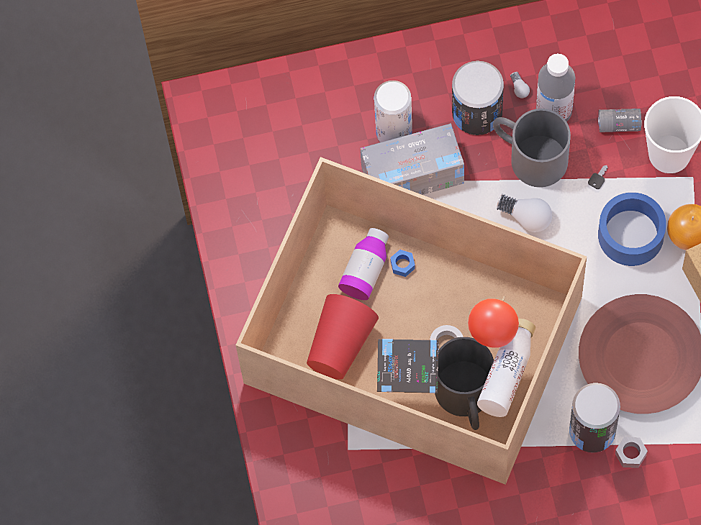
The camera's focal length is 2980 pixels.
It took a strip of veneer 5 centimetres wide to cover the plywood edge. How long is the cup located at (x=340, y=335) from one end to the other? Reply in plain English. 11 centimetres or so.
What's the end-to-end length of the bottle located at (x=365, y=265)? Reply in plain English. Approximately 11 centimetres.
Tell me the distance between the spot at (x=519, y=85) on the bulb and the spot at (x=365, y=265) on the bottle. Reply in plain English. About 37 centimetres, straight-line.
